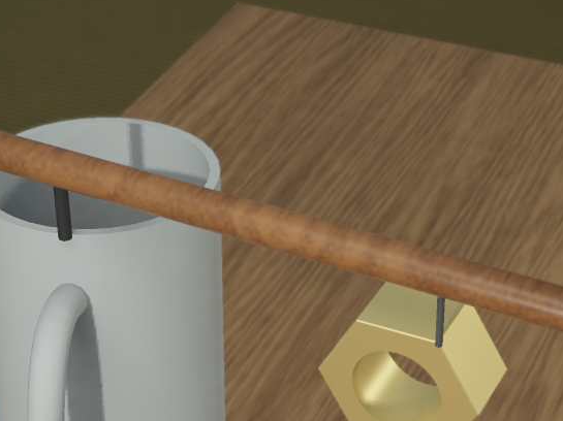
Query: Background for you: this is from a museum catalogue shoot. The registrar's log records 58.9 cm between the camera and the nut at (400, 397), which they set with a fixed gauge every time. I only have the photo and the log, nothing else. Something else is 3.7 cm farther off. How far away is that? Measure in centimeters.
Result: 62.6 cm.
